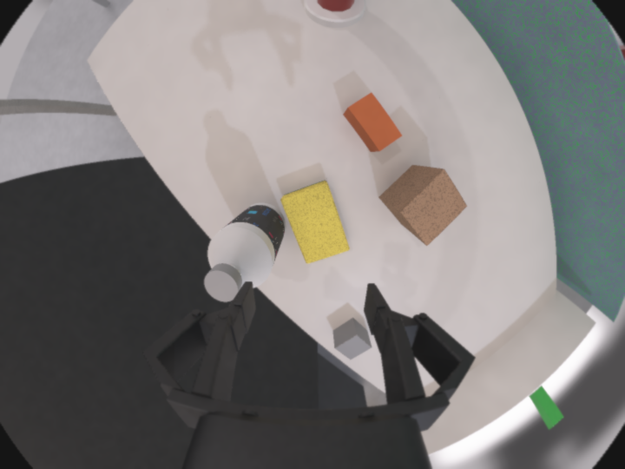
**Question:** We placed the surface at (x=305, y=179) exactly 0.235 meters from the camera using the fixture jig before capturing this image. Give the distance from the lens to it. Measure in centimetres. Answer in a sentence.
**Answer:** That's 23.5 cm.

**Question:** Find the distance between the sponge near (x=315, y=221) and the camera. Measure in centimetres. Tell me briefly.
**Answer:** 22.7 cm from the camera.

